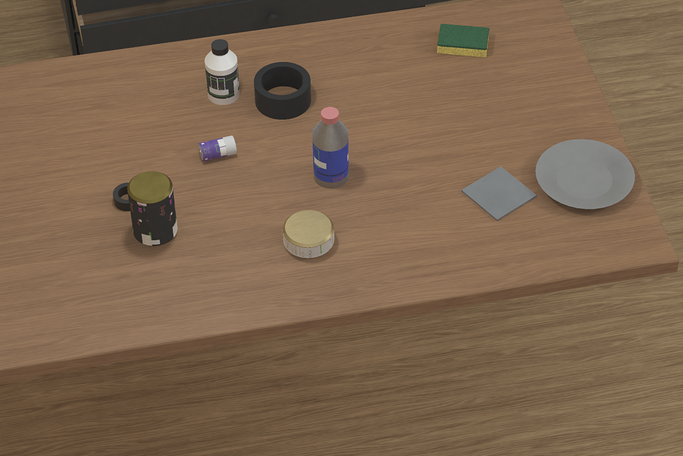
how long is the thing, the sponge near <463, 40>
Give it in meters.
Approximately 0.09 m
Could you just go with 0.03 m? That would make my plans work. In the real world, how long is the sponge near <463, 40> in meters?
Approximately 0.09 m
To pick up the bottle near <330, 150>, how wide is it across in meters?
Approximately 0.06 m
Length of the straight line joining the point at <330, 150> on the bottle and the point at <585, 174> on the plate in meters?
Approximately 0.45 m
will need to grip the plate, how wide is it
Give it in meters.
Approximately 0.17 m
